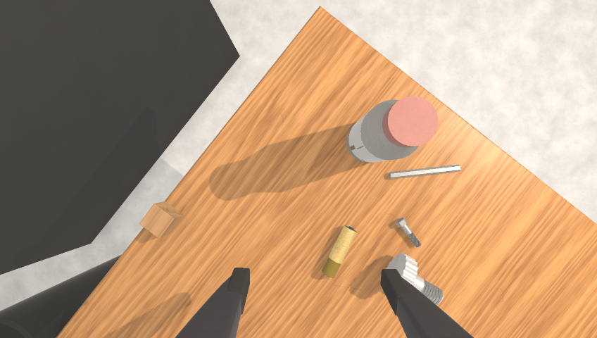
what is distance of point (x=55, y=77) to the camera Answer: Approx. 437 millimetres.
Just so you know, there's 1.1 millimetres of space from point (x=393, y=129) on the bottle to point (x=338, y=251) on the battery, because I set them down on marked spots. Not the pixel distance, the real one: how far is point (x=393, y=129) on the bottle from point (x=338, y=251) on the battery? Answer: It looks closer to 151 millimetres, so I'd double-check that 1.1 millimetres.
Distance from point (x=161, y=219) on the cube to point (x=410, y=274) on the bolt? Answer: Approx. 231 millimetres.
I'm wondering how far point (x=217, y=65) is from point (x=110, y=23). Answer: Approx. 387 millimetres.
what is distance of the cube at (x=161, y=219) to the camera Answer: Approx. 284 millimetres.
